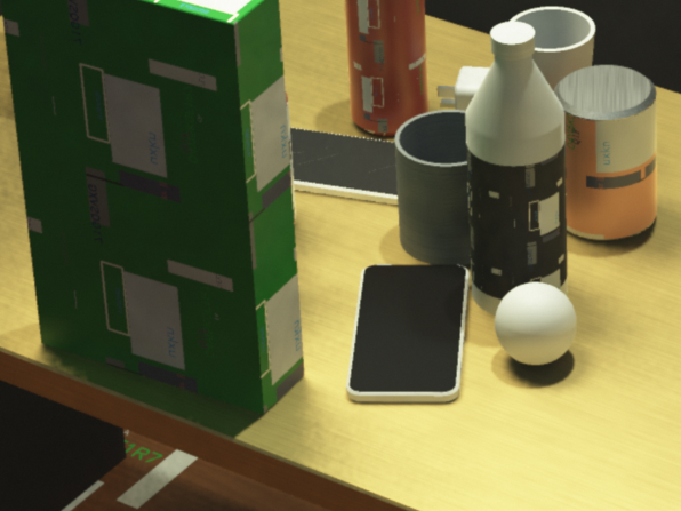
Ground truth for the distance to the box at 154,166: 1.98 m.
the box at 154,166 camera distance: 1.98 m
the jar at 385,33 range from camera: 2.23 m
